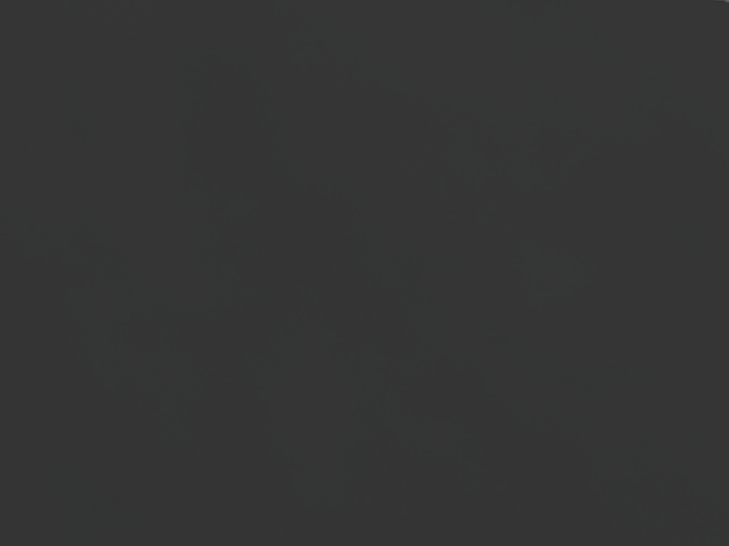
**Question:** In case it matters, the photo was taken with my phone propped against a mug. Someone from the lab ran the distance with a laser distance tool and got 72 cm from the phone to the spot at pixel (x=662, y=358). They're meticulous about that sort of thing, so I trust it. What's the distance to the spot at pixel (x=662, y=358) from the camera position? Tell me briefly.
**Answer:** The range from the camera to the spot at pixel (x=662, y=358) is 72 cm.

